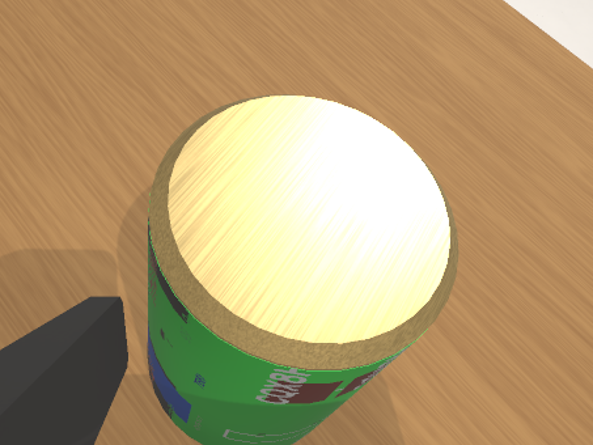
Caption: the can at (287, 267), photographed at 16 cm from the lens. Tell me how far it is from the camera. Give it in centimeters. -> 16
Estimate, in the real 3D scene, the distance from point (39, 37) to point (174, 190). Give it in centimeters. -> 27.1
